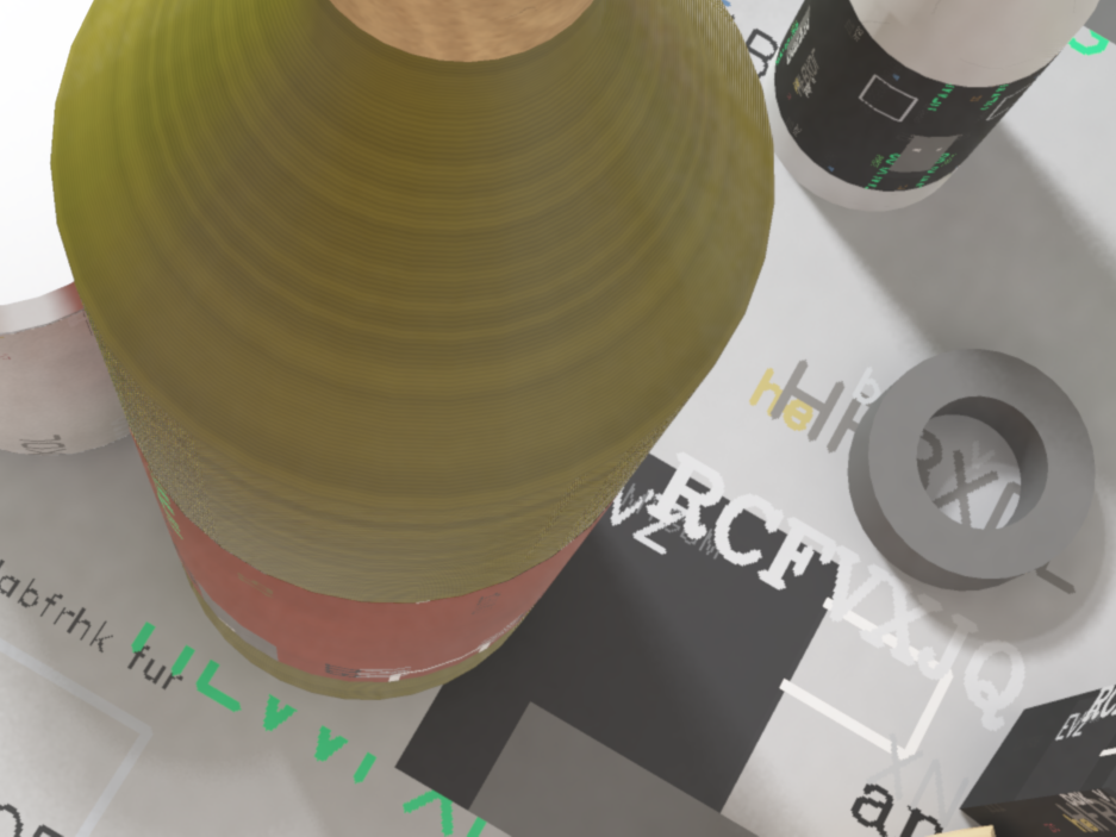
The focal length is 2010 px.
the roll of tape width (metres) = 0.058
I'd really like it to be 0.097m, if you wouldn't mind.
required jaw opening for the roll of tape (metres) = 0.058
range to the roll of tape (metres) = 0.479
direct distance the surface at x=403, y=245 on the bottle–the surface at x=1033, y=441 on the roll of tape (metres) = 0.304
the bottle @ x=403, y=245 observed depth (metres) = 0.202
